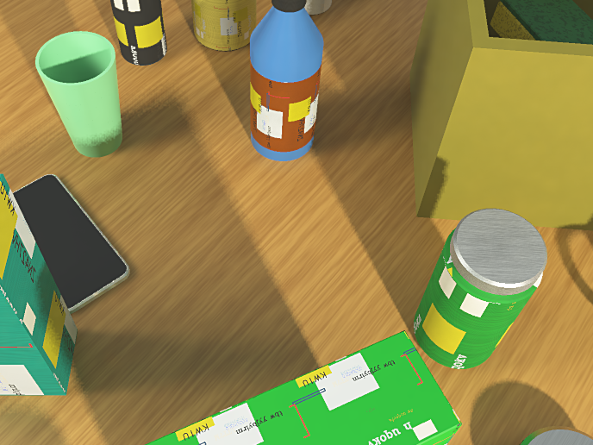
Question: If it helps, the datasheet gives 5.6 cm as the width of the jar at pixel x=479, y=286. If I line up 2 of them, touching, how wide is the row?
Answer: 11.2 cm

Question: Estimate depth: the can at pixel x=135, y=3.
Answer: 58.1 cm

